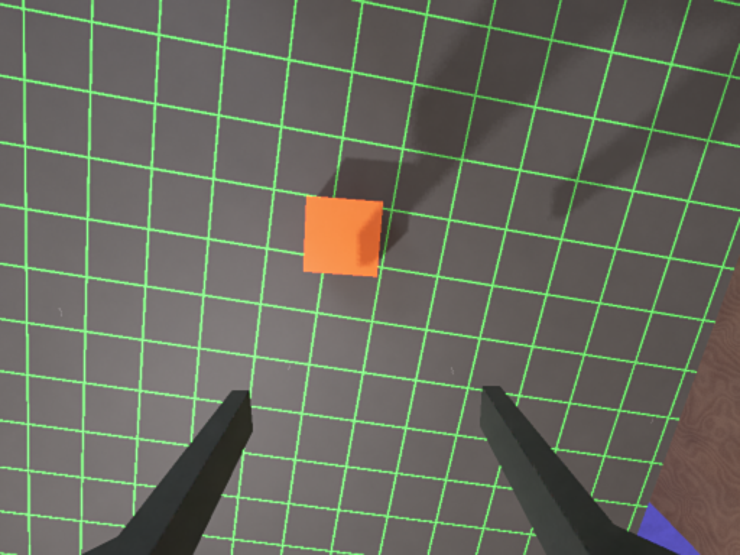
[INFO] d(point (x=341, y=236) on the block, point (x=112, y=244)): 12.3 cm.
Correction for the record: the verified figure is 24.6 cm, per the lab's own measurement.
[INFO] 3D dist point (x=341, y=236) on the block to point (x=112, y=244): 24.6 cm.
